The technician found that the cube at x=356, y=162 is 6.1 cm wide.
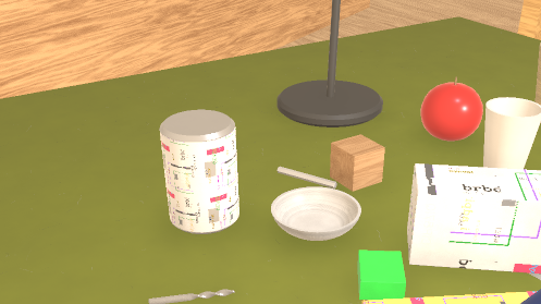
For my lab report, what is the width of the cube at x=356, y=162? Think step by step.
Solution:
Actual size = 6.1 cm (from the question)
So the width is 6.1 cm.
